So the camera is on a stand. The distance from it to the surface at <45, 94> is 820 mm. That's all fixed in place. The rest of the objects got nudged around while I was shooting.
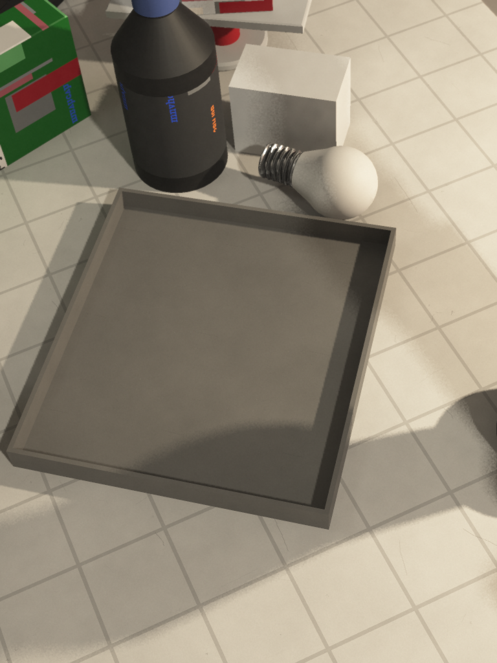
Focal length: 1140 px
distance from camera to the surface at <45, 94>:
820 mm
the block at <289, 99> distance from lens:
777 mm
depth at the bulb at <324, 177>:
751 mm
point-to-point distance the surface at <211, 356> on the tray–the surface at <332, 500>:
133 mm
